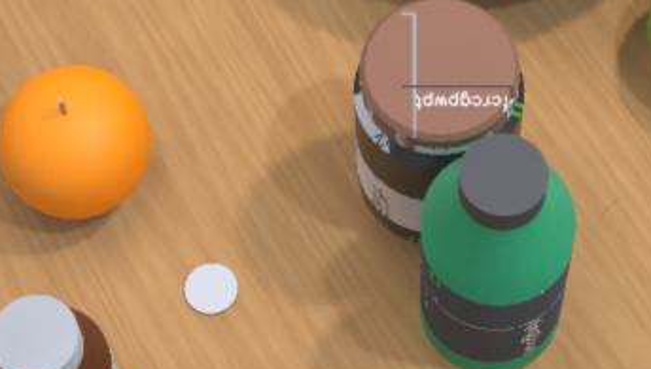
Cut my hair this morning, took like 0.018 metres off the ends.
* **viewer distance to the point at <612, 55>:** 0.868 metres
